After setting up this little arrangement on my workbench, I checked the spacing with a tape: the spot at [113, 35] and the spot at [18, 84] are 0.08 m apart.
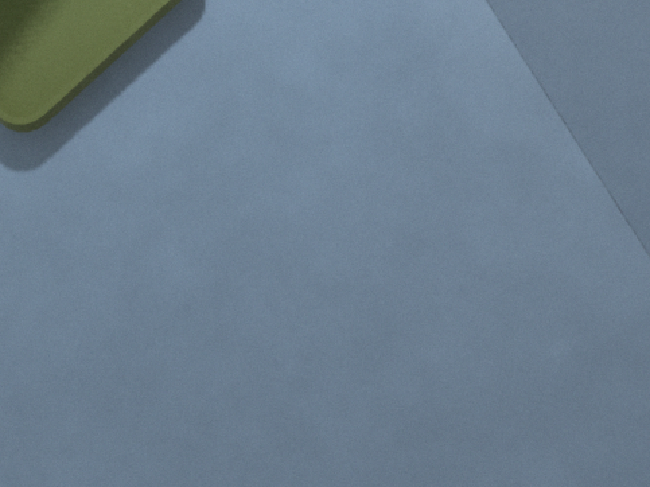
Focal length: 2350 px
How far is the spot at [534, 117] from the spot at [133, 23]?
0.31 m
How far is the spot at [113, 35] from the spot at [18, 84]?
0.08 m
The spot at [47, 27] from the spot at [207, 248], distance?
0.21 m
